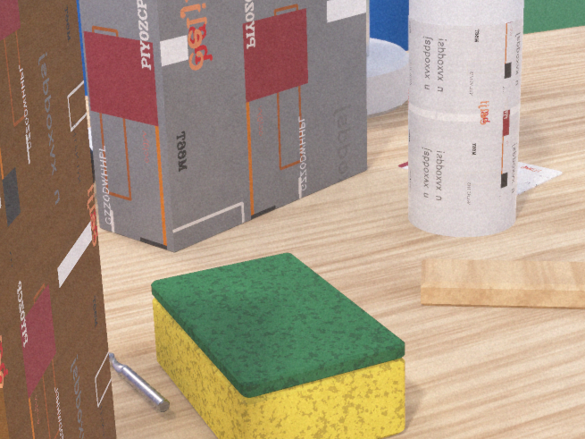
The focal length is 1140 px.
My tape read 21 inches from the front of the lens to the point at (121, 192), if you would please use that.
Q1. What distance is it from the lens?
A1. 21 inches

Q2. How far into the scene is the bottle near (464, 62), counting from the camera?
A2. 19.7 inches

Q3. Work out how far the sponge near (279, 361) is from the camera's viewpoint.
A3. 13.8 inches

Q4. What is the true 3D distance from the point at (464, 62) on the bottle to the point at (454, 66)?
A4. 0.2 inches

